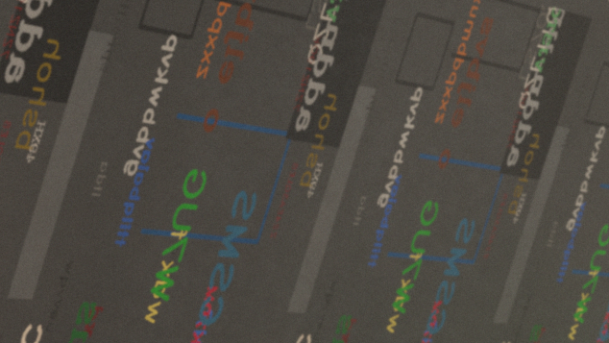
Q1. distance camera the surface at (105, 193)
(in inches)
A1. 21.8 inches

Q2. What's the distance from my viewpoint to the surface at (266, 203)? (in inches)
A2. 23.9 inches

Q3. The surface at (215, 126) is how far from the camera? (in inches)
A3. 22.9 inches

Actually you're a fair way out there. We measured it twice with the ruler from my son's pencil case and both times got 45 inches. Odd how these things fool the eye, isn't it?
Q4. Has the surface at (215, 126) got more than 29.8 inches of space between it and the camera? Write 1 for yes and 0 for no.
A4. 1

